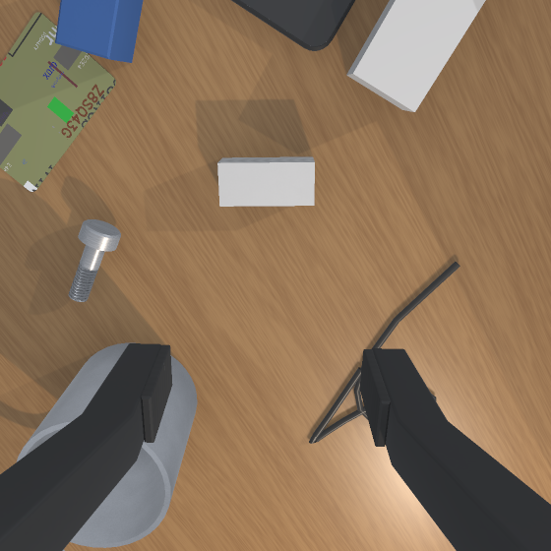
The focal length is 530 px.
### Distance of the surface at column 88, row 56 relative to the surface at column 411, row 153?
Just about 190 millimeters.

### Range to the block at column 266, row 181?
290 millimeters, roughly.

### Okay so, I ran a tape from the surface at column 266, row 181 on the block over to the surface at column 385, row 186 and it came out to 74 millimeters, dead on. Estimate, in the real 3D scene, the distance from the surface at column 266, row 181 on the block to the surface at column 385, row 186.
The stated value is 74 millimeters.

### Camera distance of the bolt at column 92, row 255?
314 millimeters.

